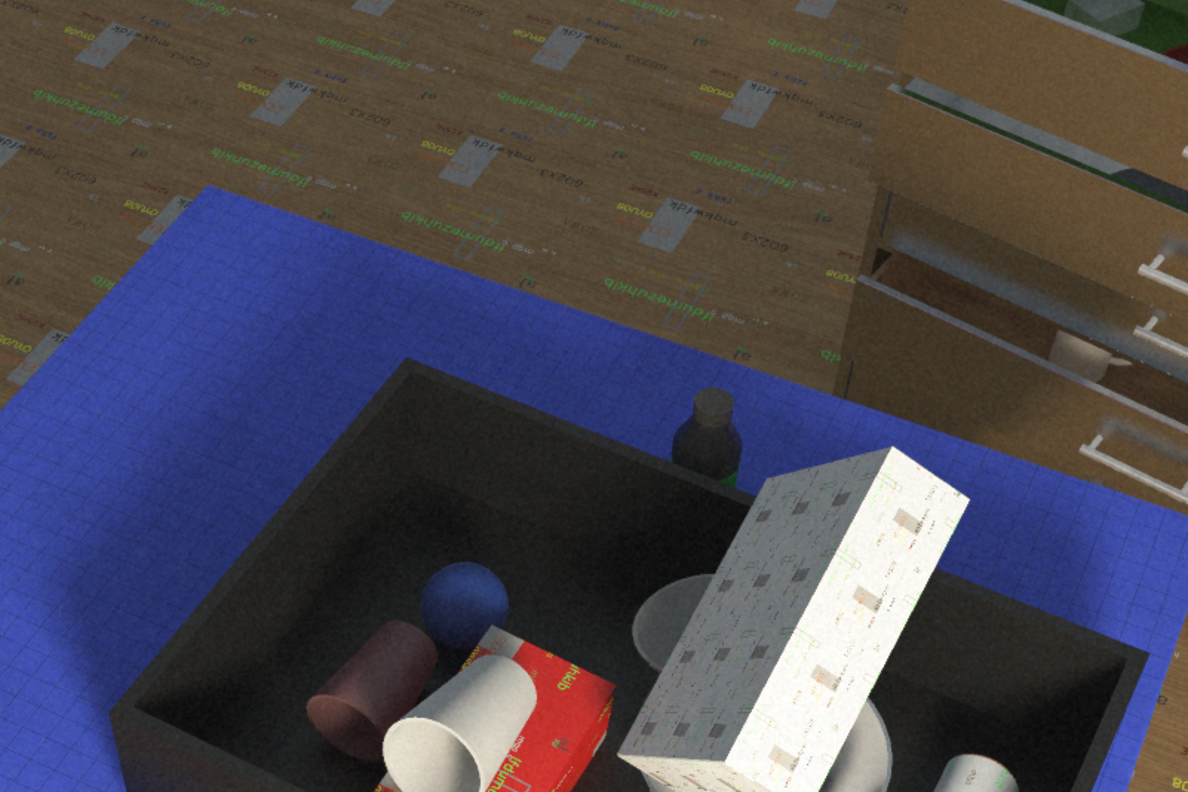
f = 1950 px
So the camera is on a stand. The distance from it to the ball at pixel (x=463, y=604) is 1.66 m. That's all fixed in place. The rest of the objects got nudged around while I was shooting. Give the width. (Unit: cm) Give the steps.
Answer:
Depth: about 166.0 cm (from the question)
Edge pixels: (428, 629), (499, 578)
Span in pixels = sqrt((499 - 428)^2 + (629 - 578)^2) = 87 px
Physical span = depth * span in pixels / focal length = 166.0 * 87 / 1950 = 7.4 cm
